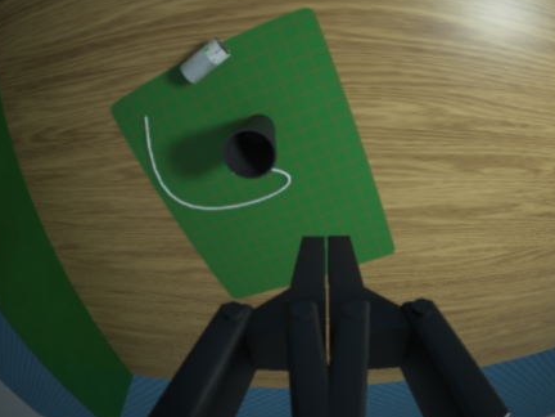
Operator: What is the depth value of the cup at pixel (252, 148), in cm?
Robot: 45.5 centimeters
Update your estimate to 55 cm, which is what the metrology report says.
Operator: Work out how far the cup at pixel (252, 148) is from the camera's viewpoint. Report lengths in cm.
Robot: 55 centimeters
